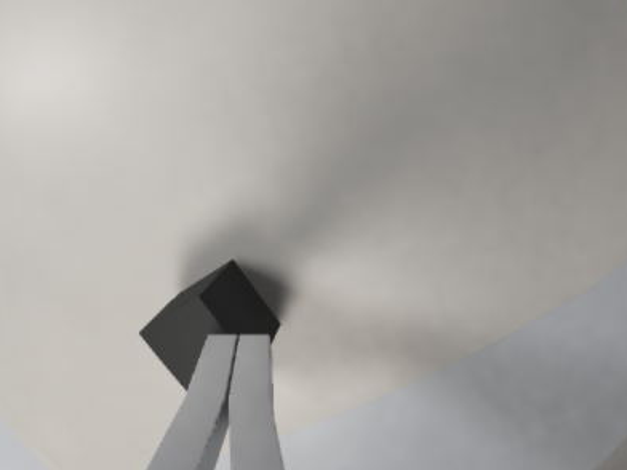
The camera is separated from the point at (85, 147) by 148 millimeters.
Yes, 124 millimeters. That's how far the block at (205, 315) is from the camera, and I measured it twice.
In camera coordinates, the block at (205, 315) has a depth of 124 millimeters.
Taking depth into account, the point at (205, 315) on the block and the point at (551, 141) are 123 millimeters apart.
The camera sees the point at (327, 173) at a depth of 135 millimeters.
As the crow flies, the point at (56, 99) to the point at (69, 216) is 50 millimeters.
